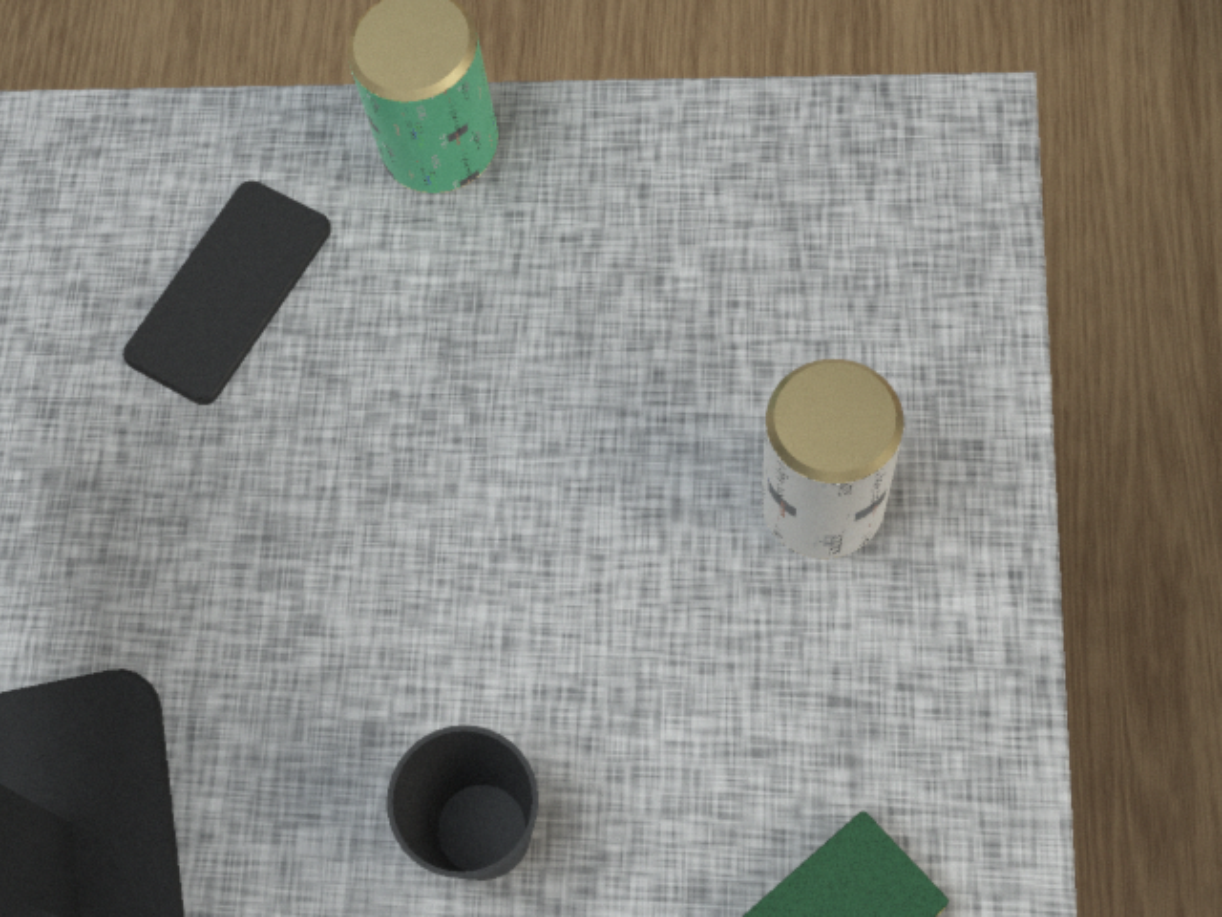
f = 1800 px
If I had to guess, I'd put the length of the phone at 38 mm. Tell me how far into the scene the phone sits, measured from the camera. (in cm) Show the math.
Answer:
Real span: about 14.0 cm
Edges: (162, 384), (290, 199)
Span in pixels = sqrt((290 - 162)^2 + (384 - 199)^2) = 225 px
Depth = focal length * real span / span in pixels = 1800 * 14.0 / 225 = 112.0 cm
